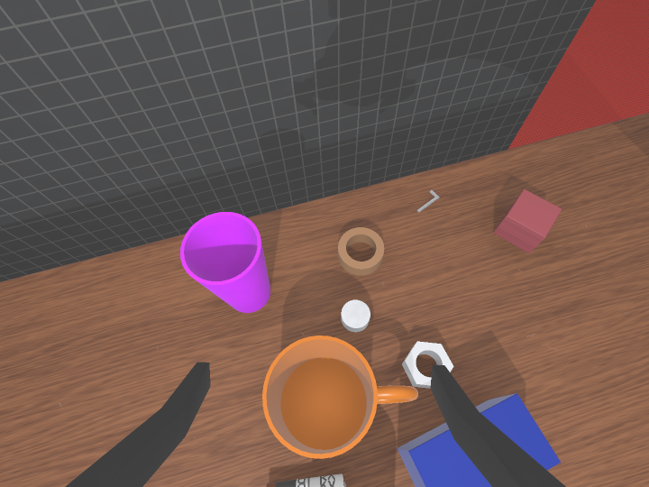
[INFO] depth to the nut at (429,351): 0.371m.
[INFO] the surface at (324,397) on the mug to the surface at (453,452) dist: 0.124m.
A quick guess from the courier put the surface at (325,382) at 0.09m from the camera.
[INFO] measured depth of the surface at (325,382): 0.374m.
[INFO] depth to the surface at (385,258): 0.432m.
